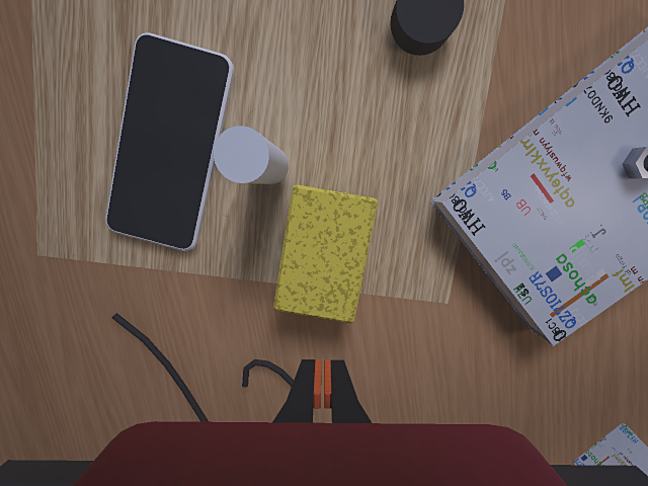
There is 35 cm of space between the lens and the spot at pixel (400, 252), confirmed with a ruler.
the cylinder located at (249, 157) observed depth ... 22.5 cm.
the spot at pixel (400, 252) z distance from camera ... 35 cm.
